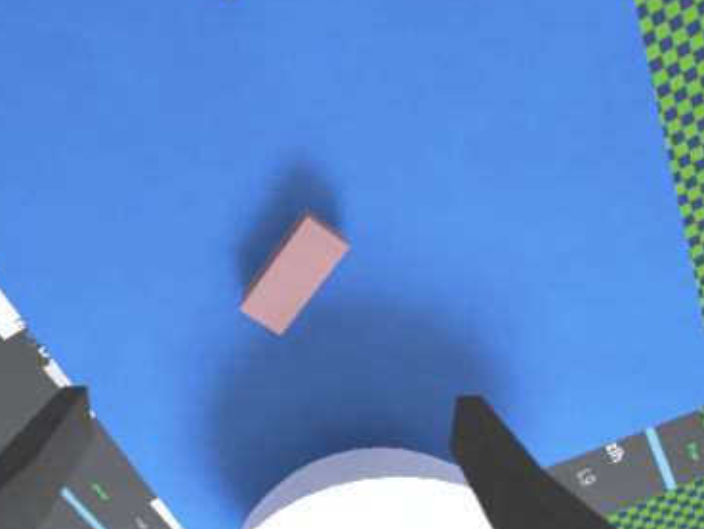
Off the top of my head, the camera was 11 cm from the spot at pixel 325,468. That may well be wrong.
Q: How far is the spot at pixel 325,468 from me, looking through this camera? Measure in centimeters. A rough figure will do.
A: 24 cm
